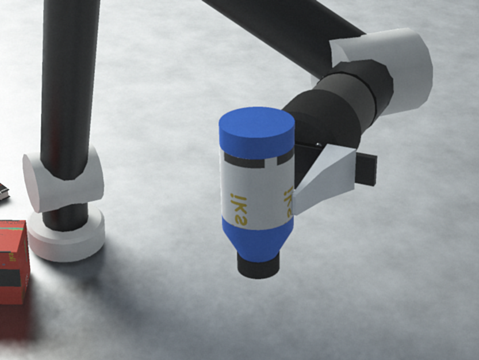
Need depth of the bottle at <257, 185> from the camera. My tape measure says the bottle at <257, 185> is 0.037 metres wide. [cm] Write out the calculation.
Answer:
Real size = 3.7 cm (your figure)
Opposite edges: (221, 192), (292, 192)
Apparent size = 292 − 221 = 71 px
Focal length ≈ 900 px
Depth = focal length × real size ÷ apparent size = 900 × 3.7 ÷ 71 = 46.9 cm
